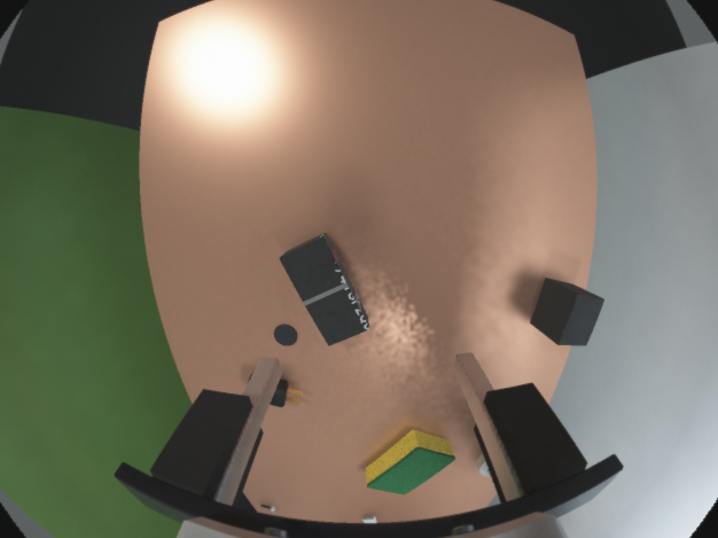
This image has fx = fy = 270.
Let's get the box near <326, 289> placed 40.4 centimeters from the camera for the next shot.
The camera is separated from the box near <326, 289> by 20.7 centimeters.
